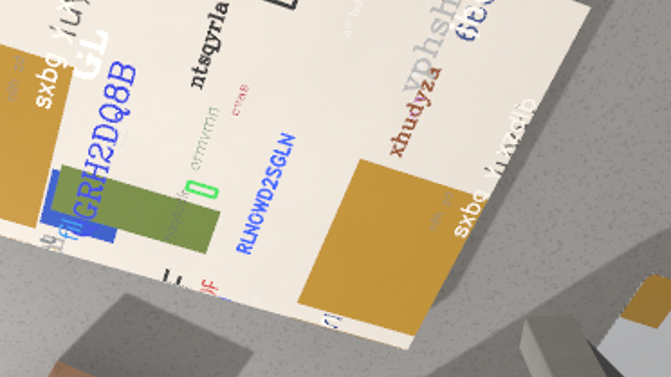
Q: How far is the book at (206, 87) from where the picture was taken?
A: The book at (206, 87) is at a depth of 275 millimetres.
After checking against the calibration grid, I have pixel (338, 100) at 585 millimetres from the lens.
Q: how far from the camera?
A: Pixel (338, 100) sits 585 millimetres from the camera.
